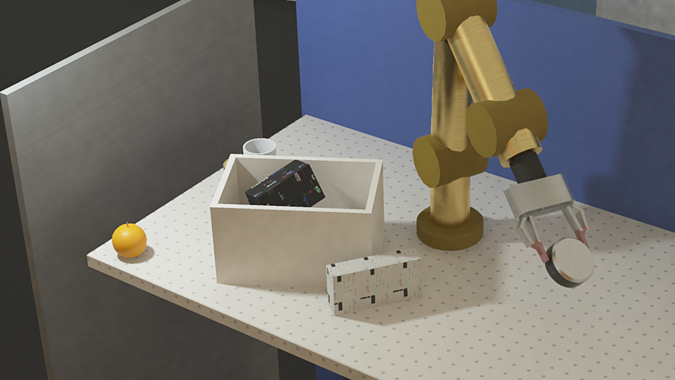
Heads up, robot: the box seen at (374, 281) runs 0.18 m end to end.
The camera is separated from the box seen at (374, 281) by 2.72 m.
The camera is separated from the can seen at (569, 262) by 2.57 m.
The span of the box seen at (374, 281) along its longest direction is 0.18 m.
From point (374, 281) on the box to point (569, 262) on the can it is 0.37 m.
